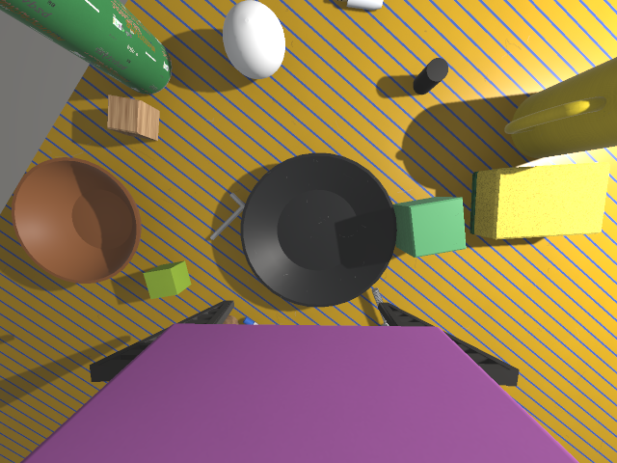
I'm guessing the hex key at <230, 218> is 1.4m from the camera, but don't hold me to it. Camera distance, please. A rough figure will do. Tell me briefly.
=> About 0.25m.
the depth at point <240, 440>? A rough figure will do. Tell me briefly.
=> 0.04m from the camera.
